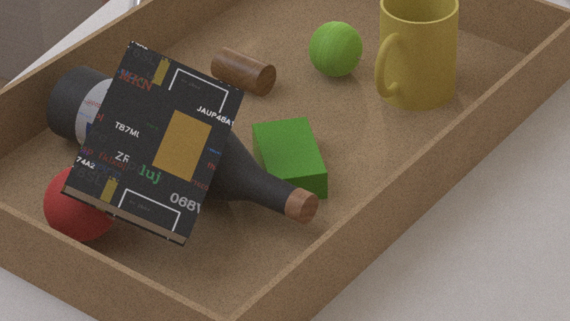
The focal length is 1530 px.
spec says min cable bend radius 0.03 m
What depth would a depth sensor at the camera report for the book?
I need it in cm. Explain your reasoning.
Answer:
Physical size ≈ 11.9 cm
Opposite edges: (96, 117), (214, 170)
Apparent size = √((214 - 96)² + (170 - 117)²) = 129 px
Depth = focal length × physical size / apparent size = 1530 × 11.9 / 129 = 141.1 cm
